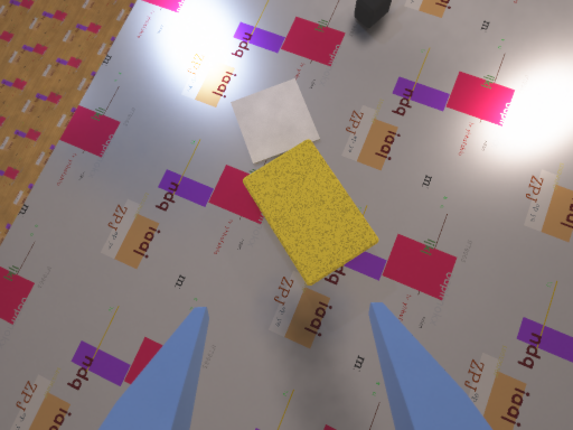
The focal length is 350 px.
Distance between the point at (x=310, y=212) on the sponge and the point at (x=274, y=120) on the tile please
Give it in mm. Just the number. 114
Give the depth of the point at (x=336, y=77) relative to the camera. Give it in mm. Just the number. 363
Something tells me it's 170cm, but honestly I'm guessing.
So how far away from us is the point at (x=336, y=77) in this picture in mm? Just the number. 363
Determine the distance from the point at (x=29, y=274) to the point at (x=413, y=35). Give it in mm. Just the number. 463
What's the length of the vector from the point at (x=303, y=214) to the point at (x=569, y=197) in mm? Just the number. 254
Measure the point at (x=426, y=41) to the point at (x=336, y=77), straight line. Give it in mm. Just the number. 103
